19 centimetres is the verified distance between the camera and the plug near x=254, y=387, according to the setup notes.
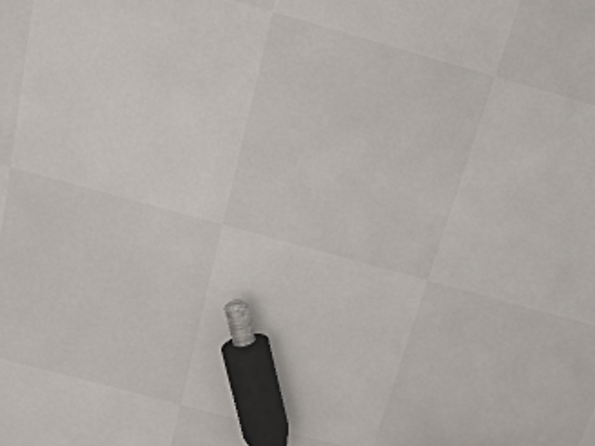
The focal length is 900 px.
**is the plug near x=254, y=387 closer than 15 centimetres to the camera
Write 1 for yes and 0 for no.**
0

